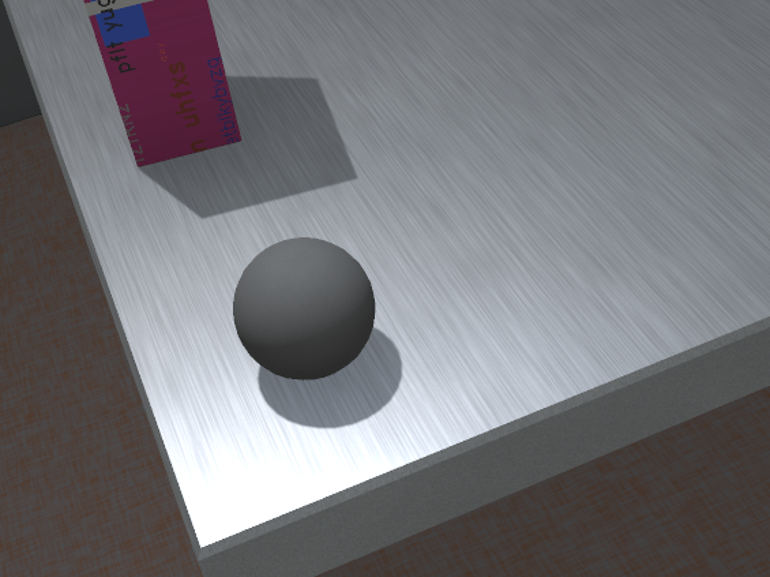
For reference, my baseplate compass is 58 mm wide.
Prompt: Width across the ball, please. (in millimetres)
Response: 39 mm

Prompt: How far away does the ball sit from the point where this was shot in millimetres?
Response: 311 mm

